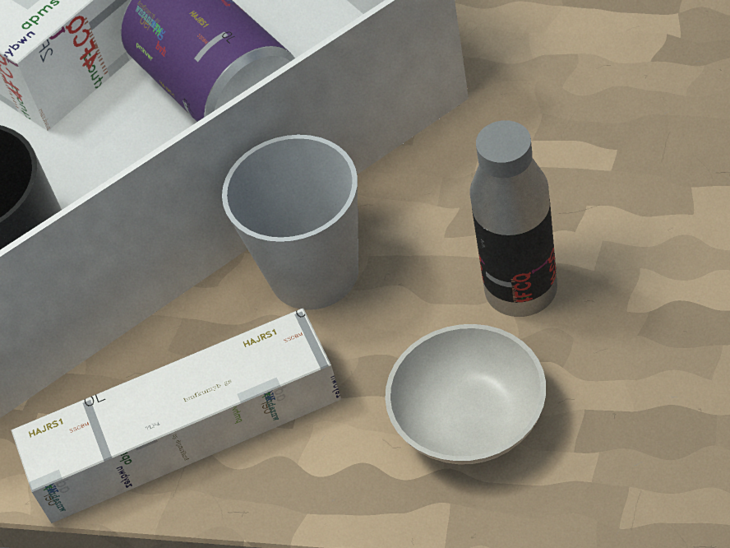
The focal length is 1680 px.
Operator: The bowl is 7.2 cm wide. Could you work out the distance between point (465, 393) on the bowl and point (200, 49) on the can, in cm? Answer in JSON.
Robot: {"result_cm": 22.7}
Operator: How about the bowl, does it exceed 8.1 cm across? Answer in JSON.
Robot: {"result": false}
